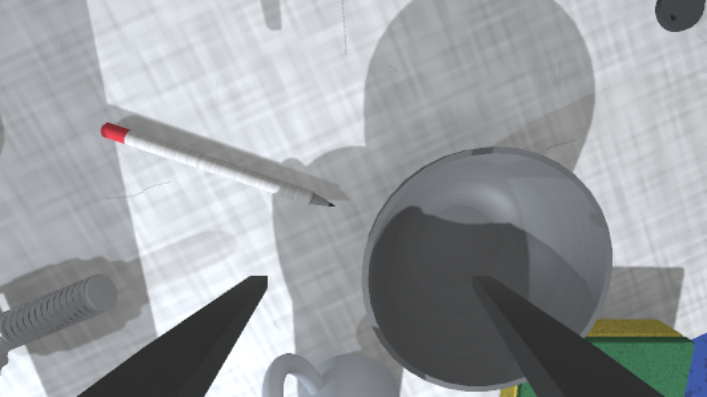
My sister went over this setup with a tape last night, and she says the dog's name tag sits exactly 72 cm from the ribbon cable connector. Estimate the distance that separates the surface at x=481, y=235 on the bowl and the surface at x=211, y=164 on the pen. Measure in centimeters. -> Approx. 16 cm.
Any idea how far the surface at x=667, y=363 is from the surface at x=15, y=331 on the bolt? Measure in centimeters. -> Approx. 35.3 cm.
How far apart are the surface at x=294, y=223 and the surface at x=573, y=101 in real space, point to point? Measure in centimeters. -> Approx. 17.9 cm.
